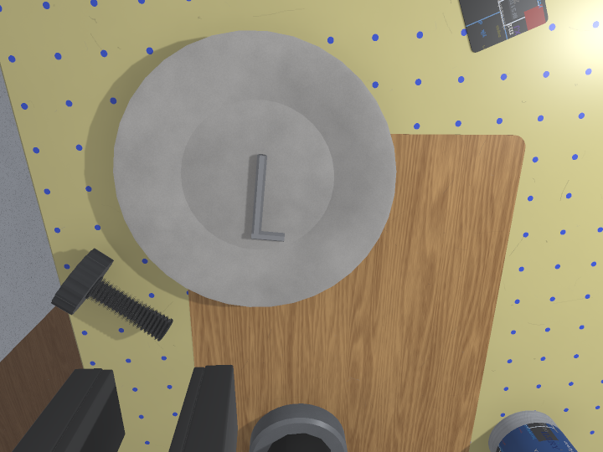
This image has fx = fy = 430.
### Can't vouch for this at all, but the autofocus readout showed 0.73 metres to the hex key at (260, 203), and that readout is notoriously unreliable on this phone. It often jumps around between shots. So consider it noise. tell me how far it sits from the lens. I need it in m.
0.314 metres

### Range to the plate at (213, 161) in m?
0.308 metres

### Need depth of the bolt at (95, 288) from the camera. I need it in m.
0.311 metres

